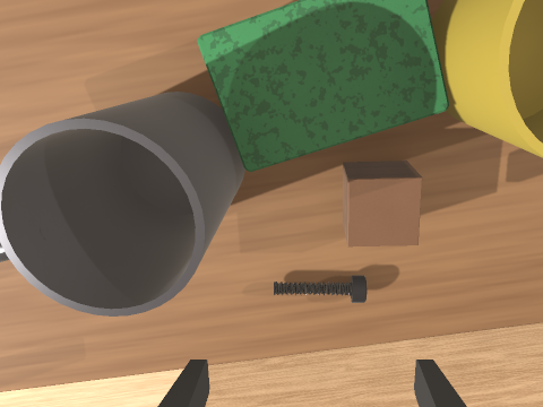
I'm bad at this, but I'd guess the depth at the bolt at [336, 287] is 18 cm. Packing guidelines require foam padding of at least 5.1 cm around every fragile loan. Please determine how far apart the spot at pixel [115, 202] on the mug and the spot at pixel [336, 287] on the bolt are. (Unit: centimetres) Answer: 12.3
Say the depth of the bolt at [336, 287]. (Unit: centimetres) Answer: 24.3
